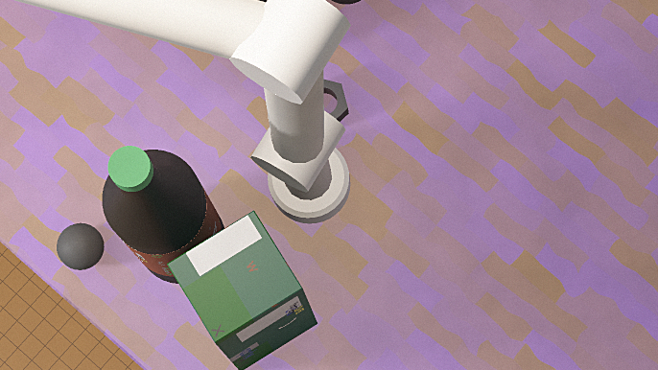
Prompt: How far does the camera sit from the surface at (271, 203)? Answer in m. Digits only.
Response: 1.68

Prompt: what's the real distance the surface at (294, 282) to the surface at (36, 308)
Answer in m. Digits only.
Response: 0.93

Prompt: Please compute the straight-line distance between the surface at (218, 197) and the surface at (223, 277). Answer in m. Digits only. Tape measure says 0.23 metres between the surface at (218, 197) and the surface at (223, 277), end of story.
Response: 0.23

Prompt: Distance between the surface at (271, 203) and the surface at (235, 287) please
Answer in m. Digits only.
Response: 0.23

